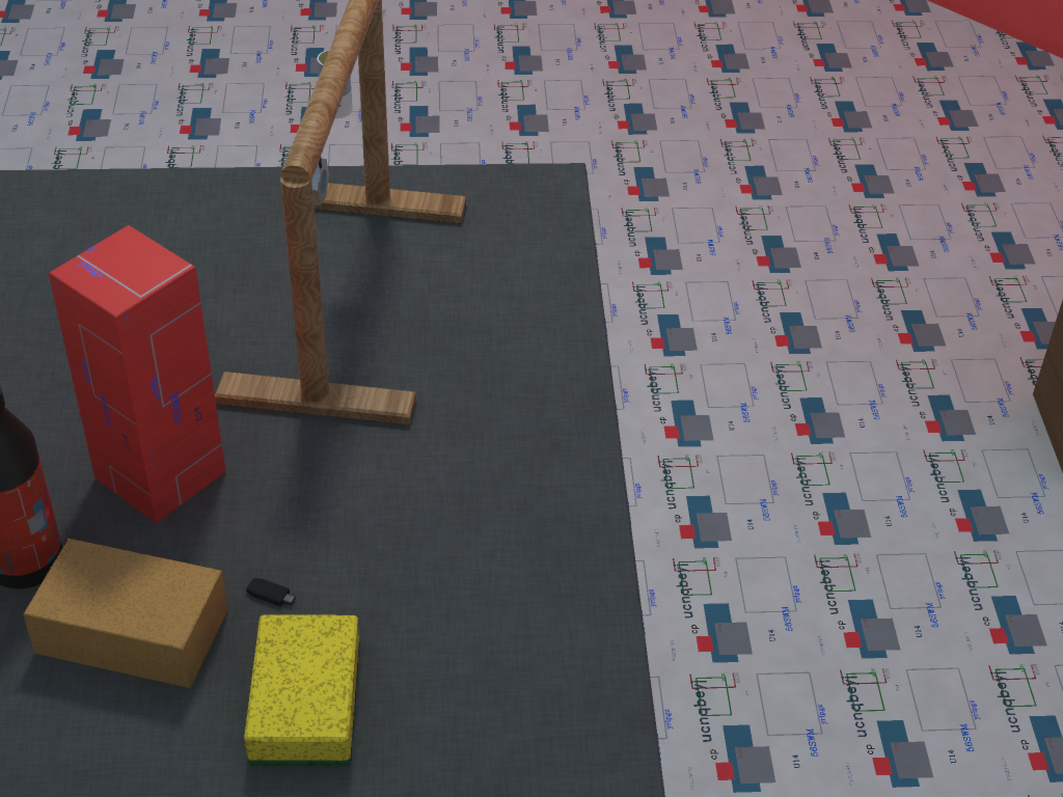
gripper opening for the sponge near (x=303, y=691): 0.07 metres.
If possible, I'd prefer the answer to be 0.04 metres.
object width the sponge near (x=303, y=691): 0.07 metres.
